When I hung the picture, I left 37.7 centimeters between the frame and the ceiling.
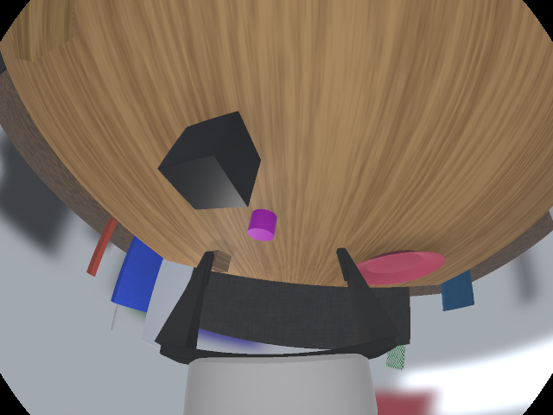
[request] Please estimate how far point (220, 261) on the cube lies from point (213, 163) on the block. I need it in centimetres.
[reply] 27.8
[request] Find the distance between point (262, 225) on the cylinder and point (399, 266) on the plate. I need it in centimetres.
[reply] 26.9
